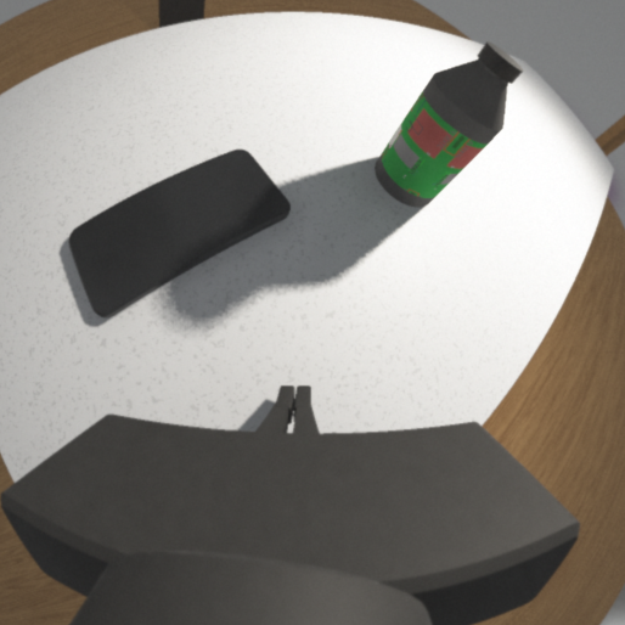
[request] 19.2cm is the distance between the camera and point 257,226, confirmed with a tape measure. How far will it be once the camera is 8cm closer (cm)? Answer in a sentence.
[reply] That comes to 11.2cm.
